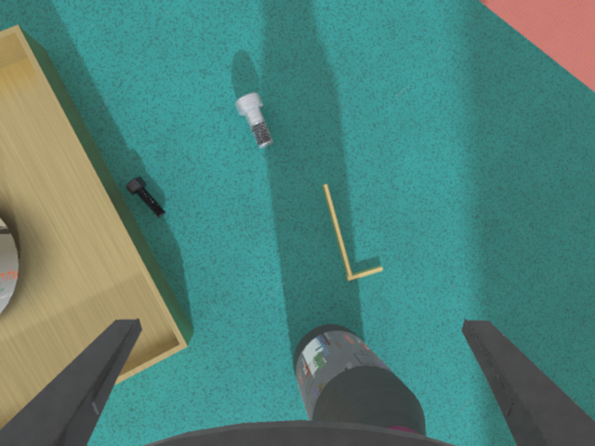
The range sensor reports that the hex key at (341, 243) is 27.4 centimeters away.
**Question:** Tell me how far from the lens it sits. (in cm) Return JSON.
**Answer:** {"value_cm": 27.4}

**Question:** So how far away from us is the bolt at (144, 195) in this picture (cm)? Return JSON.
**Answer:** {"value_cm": 25.1}

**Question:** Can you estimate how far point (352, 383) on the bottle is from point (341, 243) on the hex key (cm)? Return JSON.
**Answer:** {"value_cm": 11.3}

